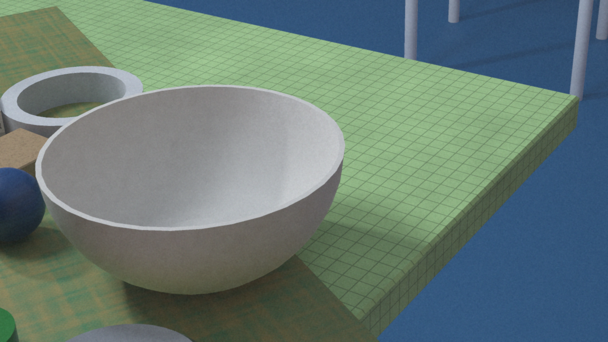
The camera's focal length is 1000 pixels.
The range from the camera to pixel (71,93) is 0.74 m.
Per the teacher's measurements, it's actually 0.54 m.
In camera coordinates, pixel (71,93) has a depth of 0.54 m.
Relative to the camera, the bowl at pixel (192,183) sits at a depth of 0.44 m.
